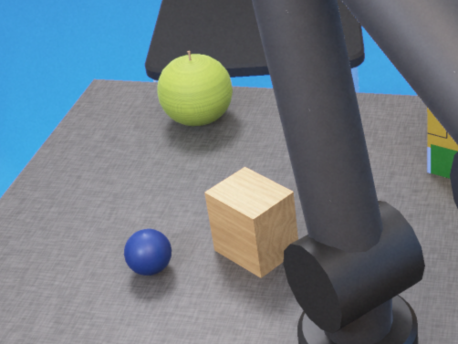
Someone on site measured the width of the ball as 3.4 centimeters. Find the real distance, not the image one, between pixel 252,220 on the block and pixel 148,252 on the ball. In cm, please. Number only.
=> 8.5
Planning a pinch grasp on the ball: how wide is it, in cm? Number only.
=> 3.4
